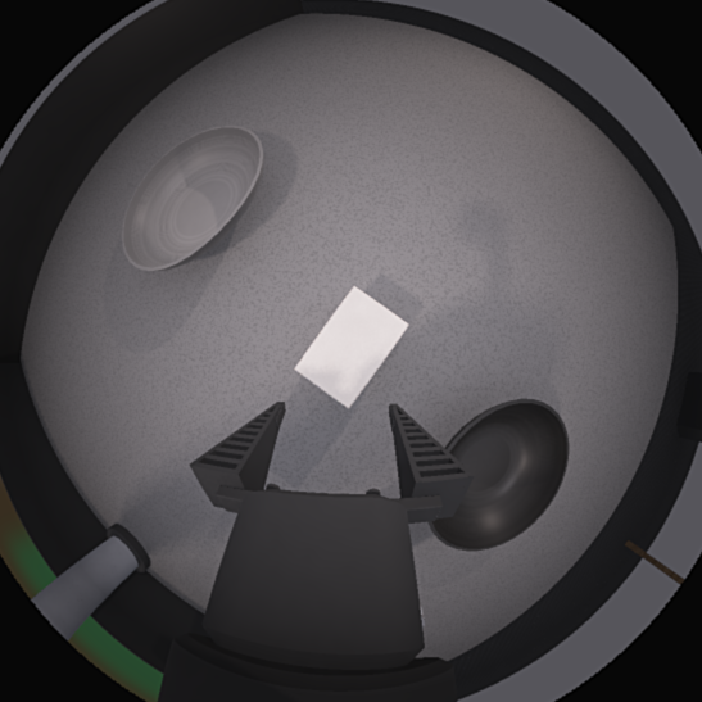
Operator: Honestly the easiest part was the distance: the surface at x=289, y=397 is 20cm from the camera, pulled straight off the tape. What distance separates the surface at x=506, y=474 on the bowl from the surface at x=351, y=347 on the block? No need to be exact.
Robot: 19cm.
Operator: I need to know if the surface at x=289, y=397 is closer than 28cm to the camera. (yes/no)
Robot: Yes.
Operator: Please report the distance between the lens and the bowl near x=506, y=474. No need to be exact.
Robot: 19cm.
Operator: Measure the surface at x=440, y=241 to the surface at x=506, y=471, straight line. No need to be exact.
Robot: 22cm.
